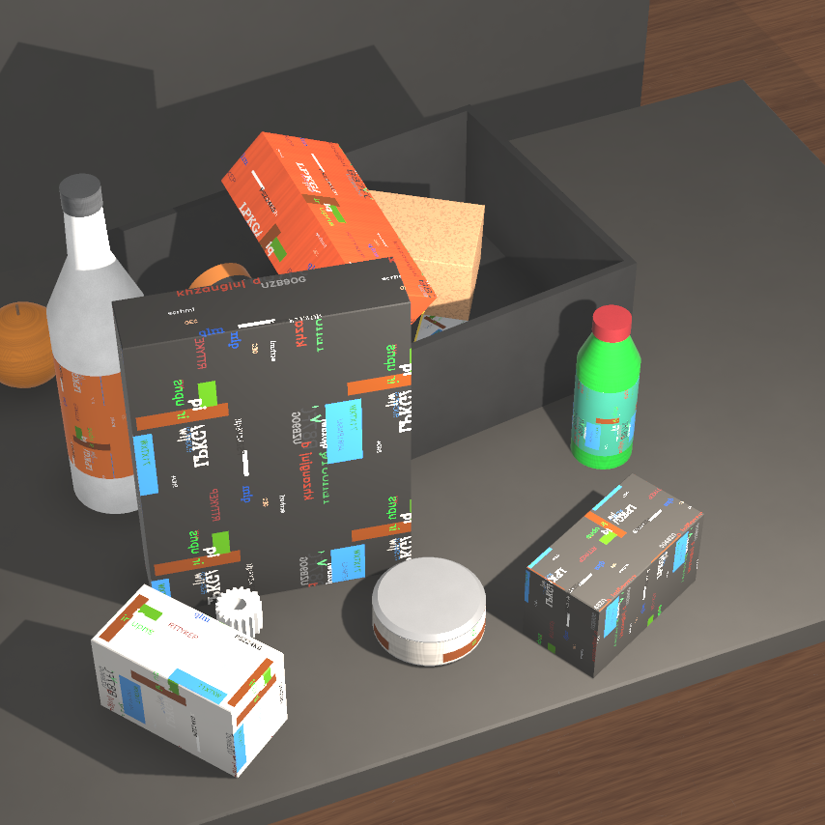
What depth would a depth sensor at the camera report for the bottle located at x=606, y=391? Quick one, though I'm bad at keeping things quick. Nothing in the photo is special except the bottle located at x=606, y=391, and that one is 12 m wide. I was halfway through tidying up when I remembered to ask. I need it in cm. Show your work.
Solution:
12 m can't be right, so I'll go by the picture.
Real size ≈ 5.0 cm
Edge pixels: (574, 384), (638, 389)
Size in pixels = √((638 − 574)² + (389 − 384)²) = 64 px
Focal length ≈ 2100 px
Depth = focal length × real size ÷ size in pixels = 2100 × 5.0 ÷ 64 = 164.1 cm
